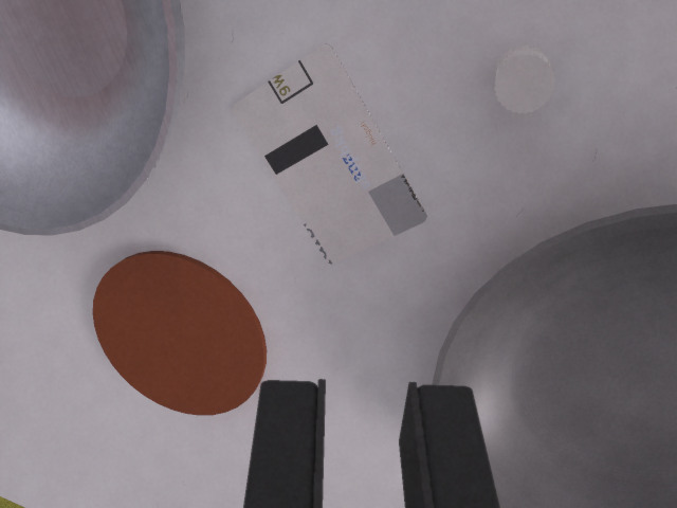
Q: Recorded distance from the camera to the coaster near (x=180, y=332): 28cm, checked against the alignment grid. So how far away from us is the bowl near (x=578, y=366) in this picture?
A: 23.1cm from the camera.
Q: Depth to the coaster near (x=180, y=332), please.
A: 28cm, as you mentioned.
